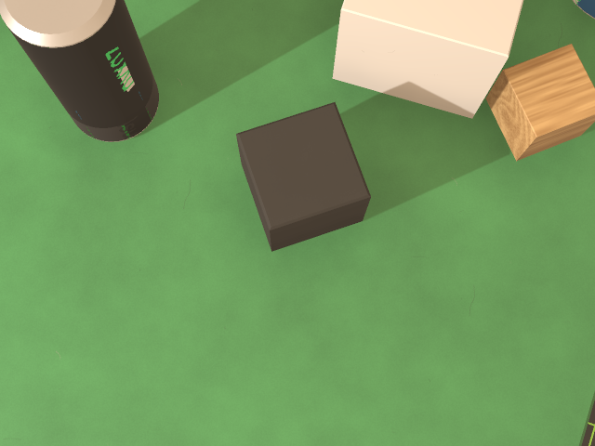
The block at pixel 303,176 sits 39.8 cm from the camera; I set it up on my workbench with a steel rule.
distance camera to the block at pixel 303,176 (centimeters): 39.8
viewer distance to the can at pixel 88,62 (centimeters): 35.7
